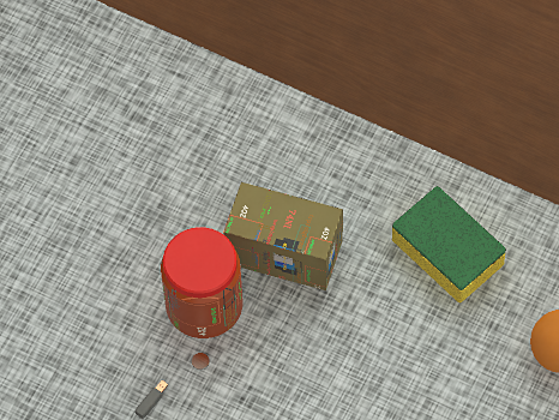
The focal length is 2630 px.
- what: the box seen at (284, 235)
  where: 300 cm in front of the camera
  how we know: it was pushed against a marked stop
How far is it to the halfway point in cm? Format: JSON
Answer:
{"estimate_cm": 150}
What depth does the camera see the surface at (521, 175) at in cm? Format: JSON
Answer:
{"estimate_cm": 376}
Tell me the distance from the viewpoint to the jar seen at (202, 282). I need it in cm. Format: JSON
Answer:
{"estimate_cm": 293}
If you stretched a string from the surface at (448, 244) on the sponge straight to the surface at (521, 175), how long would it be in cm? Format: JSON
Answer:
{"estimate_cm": 74}
